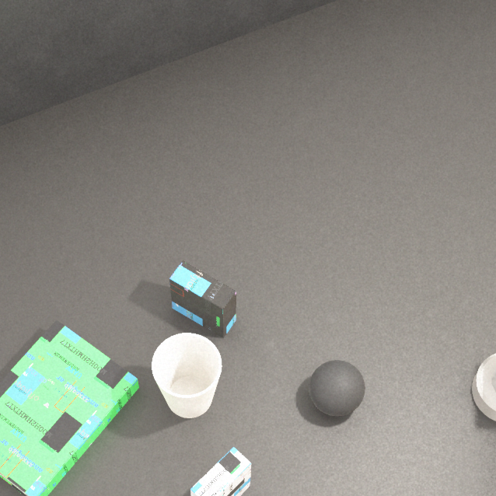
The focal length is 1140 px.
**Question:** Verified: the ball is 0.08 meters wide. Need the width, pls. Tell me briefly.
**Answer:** 0.08 meters

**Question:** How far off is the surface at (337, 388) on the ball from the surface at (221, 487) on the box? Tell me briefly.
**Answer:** I get 0.23 meters.

